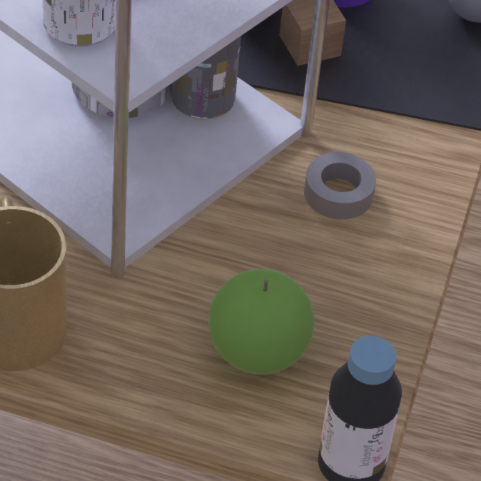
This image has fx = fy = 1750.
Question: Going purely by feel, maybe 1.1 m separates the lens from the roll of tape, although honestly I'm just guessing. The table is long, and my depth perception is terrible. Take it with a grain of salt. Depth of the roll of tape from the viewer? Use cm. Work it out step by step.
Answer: True span ≈ 5.4 cm
Edges: (306, 180), (374, 190)
Span in the image = √((374 - 306)² + (190 - 180)²) = 69 px
Depth = focal length × true span / span in the image = 1750 × 5.4 / 69 = 137.0 cm
